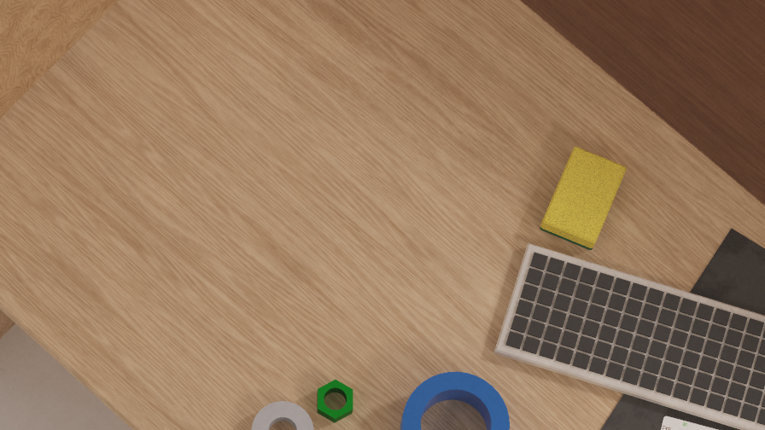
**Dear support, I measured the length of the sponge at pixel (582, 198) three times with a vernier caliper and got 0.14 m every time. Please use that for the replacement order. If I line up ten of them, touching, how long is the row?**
1.4 m

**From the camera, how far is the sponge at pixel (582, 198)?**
~3.62 m

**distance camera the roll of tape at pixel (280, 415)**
~3.55 m

